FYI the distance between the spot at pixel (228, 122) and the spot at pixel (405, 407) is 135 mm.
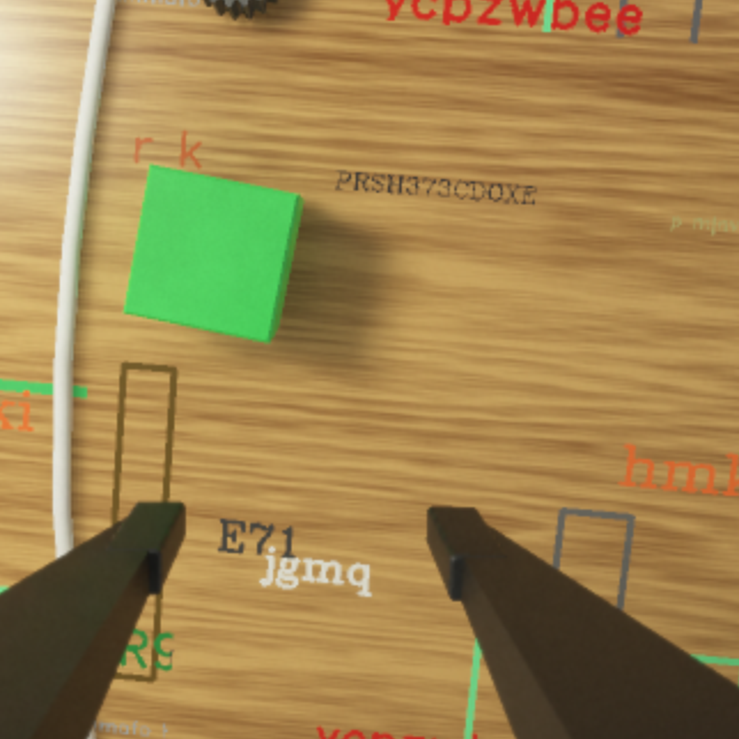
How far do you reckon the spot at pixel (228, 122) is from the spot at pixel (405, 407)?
135 mm.

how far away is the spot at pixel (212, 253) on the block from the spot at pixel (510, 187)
Roughly 126 mm.

